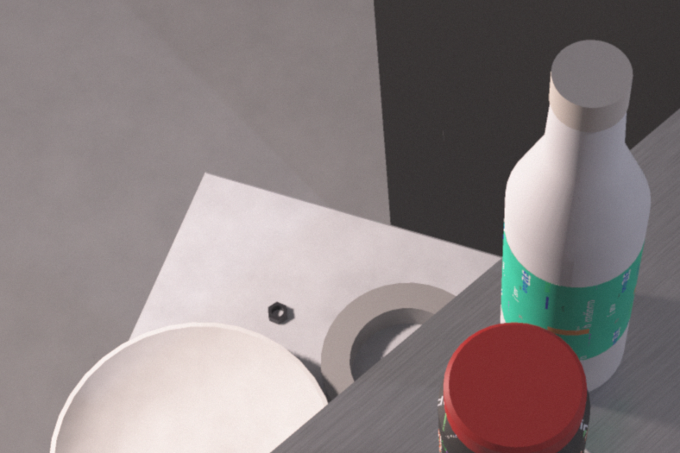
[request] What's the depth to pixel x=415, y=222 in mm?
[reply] 2038mm
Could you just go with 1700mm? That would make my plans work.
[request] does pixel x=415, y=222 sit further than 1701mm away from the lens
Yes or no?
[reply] yes
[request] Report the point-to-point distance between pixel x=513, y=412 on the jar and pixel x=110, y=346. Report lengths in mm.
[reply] 1501mm
